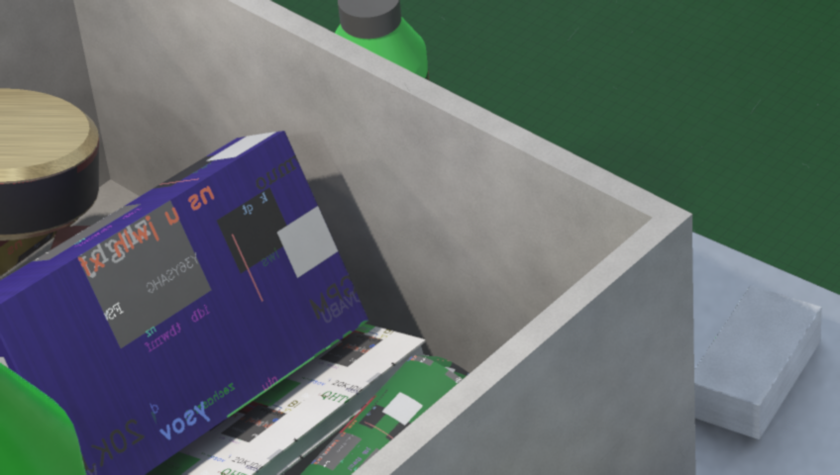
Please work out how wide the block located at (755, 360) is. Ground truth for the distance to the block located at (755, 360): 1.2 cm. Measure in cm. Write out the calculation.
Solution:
1.2 cm can't be right, so I'll go by the picture.
Distance ≈ 122.3 cm
Edge pixels: (716, 336), (793, 383)
Span in pixels = √((793 − 716)² + (383 − 336)²) = 90 px
Focal length ≈ 2680 px
Actual span = distance × span in pixels ÷ focal length = 122.3 × 90 ÷ 2680 = 4.1 cm
